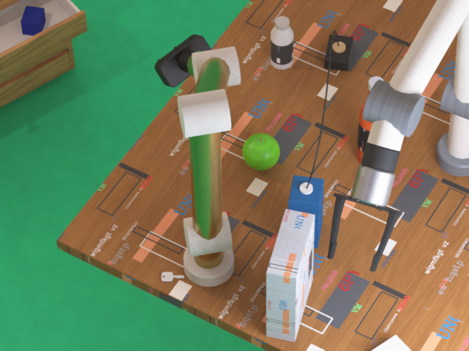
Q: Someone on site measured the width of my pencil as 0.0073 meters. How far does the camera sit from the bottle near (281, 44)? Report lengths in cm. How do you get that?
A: Actual size: about 4.7 cm
Edge pixels: (270, 42), (293, 42)
Apparent size = 293 - 270 = 23 px
Focal length: about 1900 px
Distance from the camera = focal length * actual size / apparent size = 1900 * 4.7 / 23 = 388.3 cm
